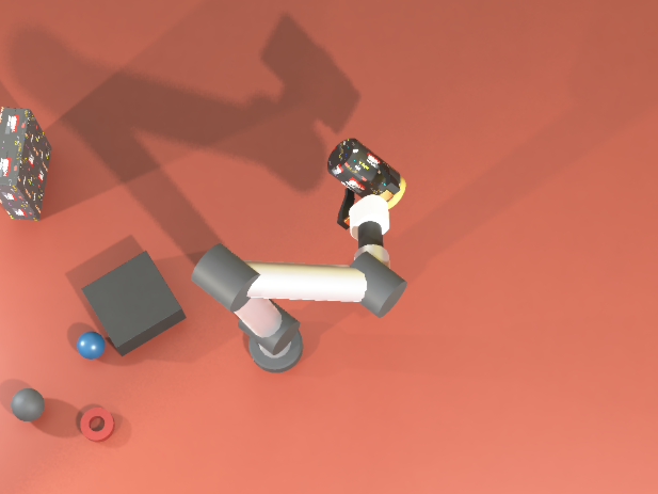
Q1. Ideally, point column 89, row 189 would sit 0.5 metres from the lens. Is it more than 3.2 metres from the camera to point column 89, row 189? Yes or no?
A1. Yes.

